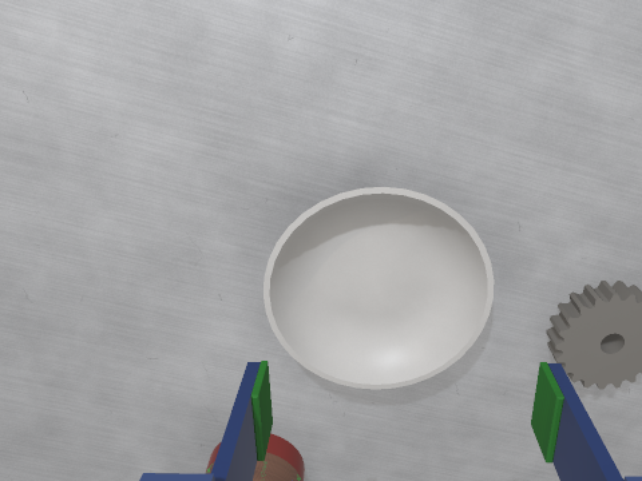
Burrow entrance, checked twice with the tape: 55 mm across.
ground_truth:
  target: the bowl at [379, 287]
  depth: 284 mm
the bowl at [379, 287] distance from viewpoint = 284 mm
